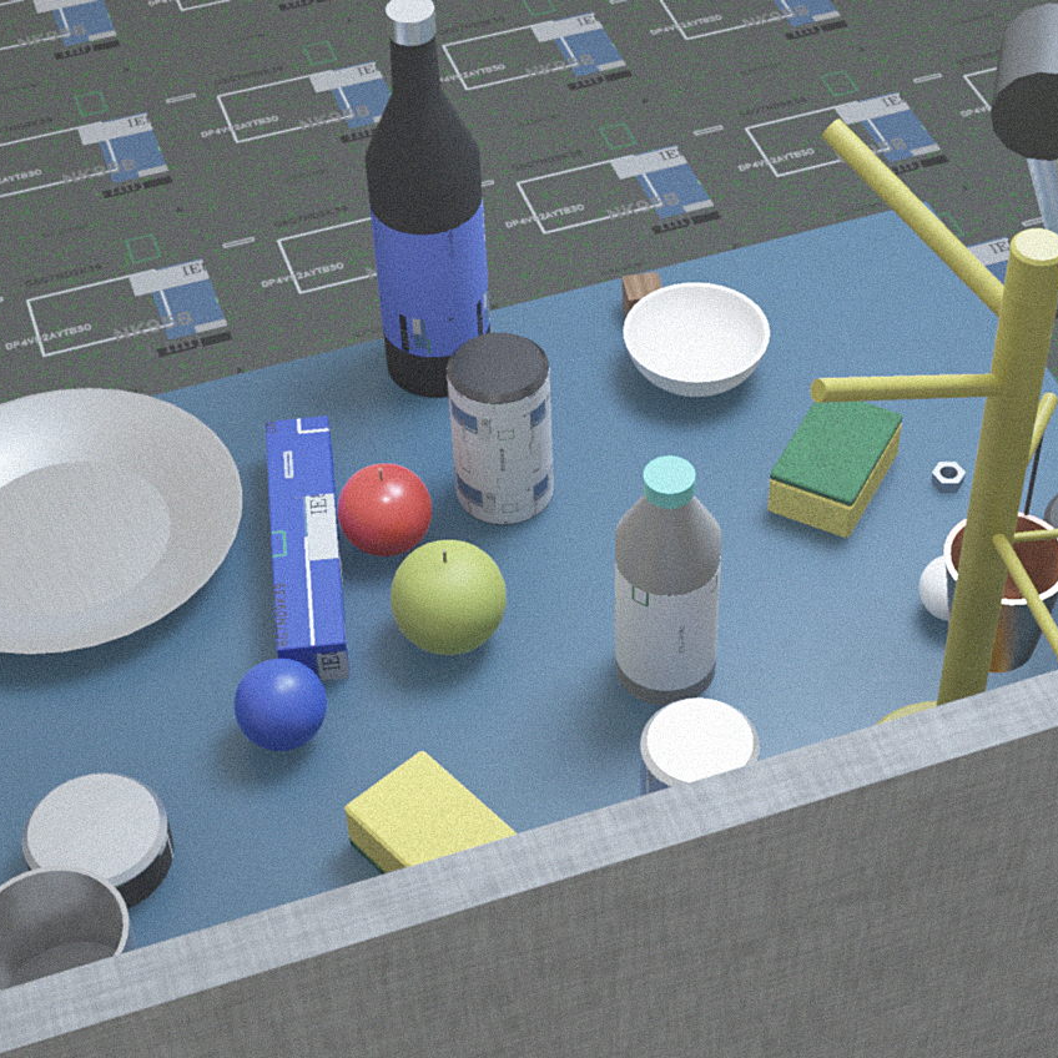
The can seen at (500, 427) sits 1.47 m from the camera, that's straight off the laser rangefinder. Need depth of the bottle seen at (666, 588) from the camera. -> 1.36 m.
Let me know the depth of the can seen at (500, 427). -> 1.47 m.
